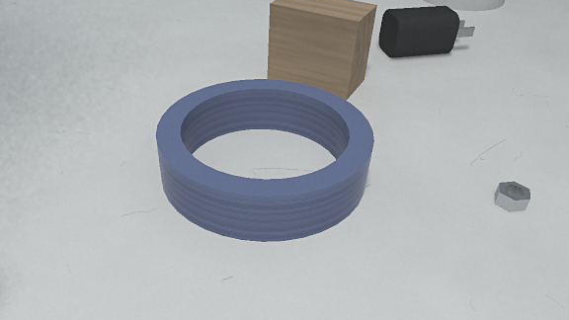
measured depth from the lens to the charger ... 32.6 centimeters
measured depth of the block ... 28.2 centimeters
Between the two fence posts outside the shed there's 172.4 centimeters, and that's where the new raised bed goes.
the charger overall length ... 6.4 centimeters
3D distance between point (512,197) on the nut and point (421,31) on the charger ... 15.6 centimeters
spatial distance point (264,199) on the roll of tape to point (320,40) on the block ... 13.5 centimeters
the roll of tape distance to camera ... 18.8 centimeters
